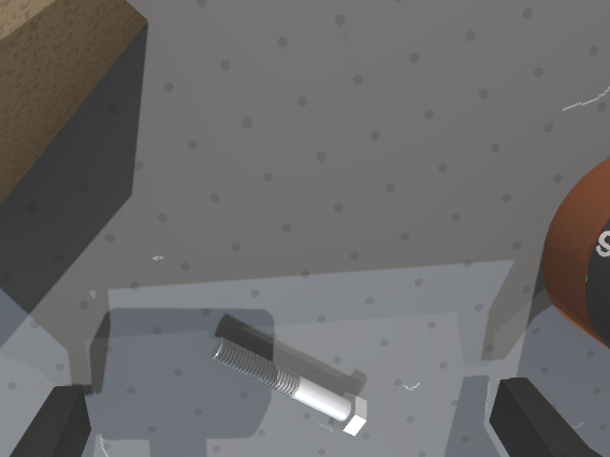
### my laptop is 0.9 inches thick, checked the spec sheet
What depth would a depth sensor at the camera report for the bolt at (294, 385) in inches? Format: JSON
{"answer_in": 4.6}

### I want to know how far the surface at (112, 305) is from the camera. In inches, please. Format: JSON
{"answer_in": 4.3}

